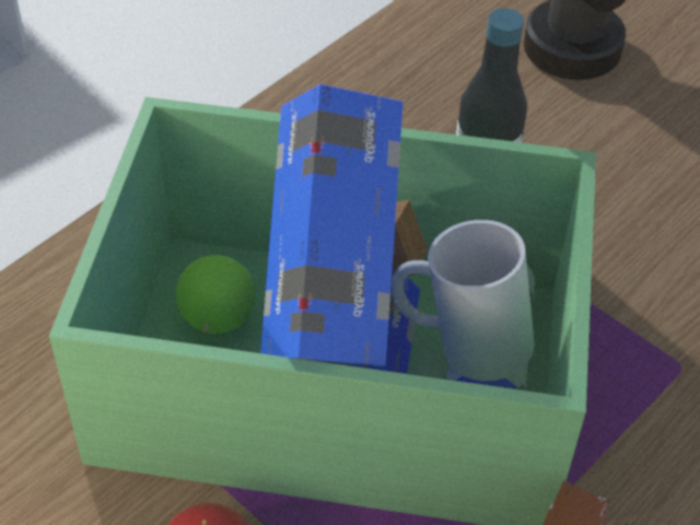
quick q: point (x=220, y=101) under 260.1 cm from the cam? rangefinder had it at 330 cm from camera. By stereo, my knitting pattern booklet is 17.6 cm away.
No
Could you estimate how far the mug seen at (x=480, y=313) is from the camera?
129.1 cm
